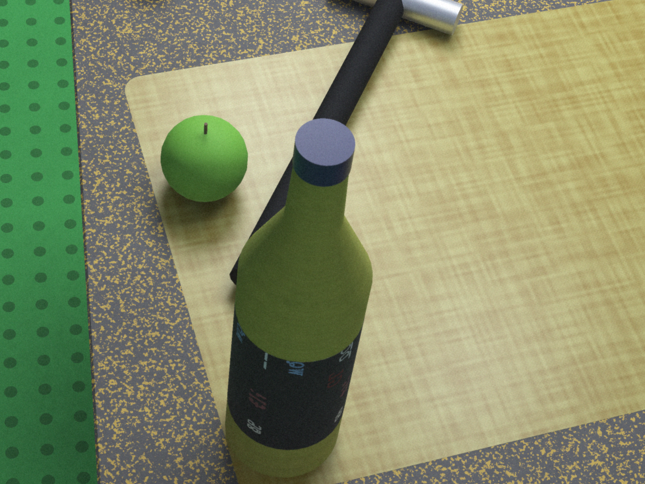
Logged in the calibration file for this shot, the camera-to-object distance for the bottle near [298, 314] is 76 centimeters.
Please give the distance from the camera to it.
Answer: 76 centimeters
